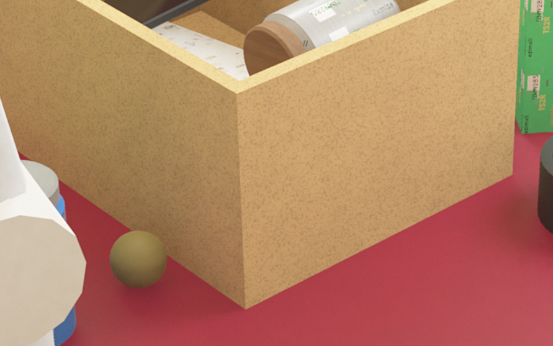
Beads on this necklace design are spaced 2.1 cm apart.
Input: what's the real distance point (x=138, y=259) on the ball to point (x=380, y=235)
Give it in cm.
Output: roughly 18.2 cm
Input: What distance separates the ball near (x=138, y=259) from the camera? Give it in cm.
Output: roughly 135.1 cm
